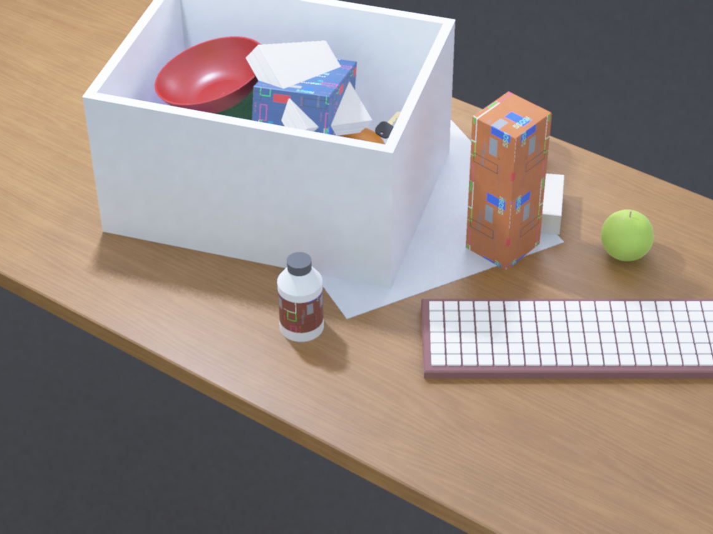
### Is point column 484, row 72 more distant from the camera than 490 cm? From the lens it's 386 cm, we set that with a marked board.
No.

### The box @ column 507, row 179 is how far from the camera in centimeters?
The depth is 196 cm.

